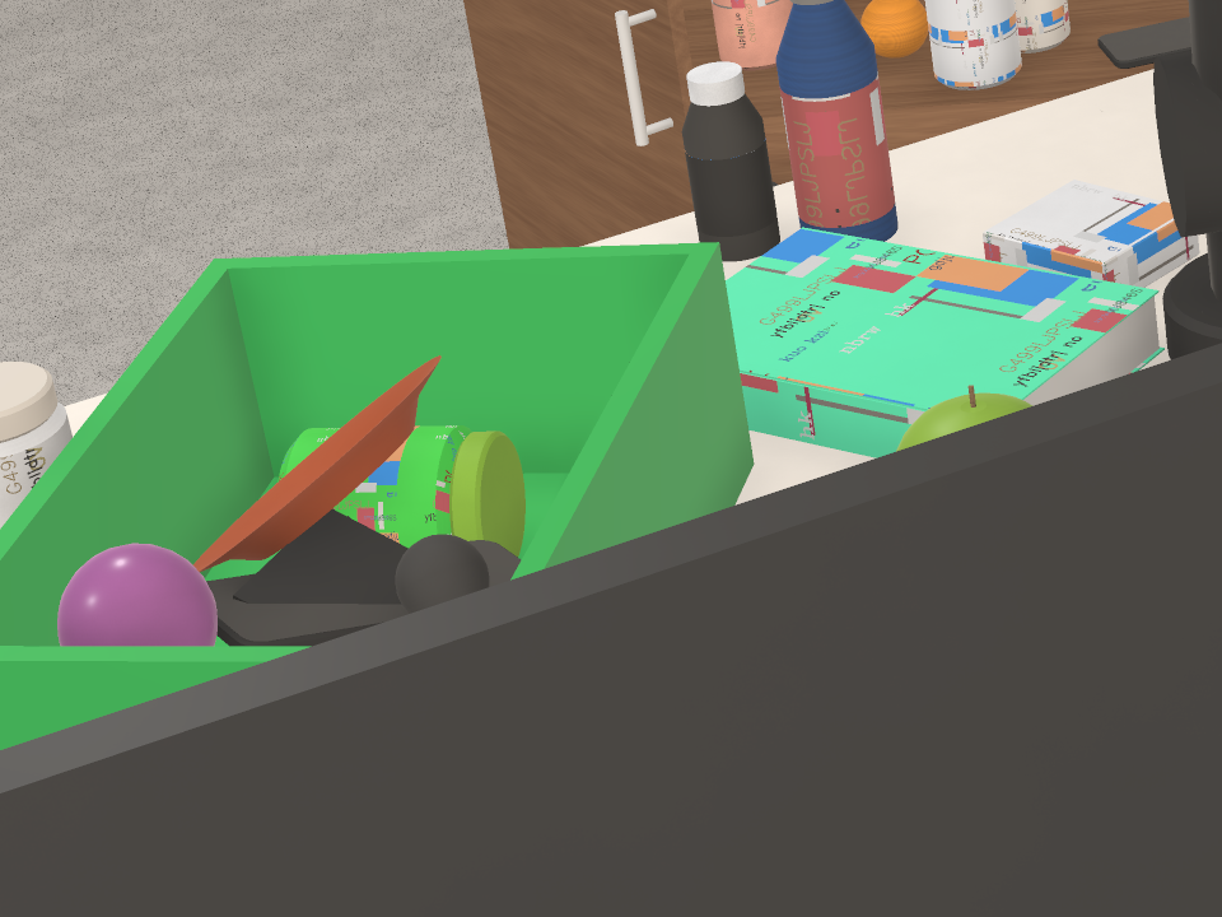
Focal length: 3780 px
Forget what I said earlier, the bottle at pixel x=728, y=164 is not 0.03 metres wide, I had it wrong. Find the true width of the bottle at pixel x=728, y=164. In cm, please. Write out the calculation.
Distance ~ 204.7 cm
Edges: (688, 167), (767, 155)
Size in pixels = sqrt((767 - 688)**2 + (167 - 155)**2) = 80 px
Actual size = distance * size in pixels / focal length = 204.7 * 80 / 3780 = 4.3 cm
